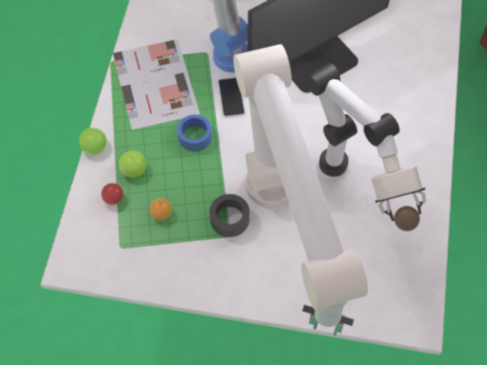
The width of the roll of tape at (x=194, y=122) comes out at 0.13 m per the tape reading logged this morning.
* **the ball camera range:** 2.72 m
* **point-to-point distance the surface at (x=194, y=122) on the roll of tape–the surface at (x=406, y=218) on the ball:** 0.94 m
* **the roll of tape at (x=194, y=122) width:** 0.13 m
